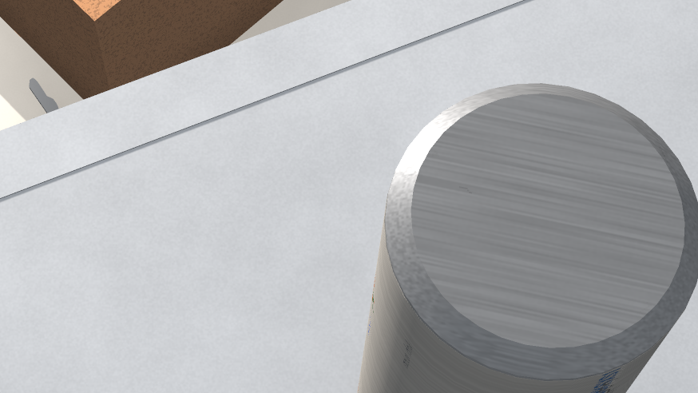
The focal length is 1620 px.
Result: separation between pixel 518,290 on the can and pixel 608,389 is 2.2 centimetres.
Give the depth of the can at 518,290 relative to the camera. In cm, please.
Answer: 20.7 cm
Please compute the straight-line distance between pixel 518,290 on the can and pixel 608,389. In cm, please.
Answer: 2.2 cm
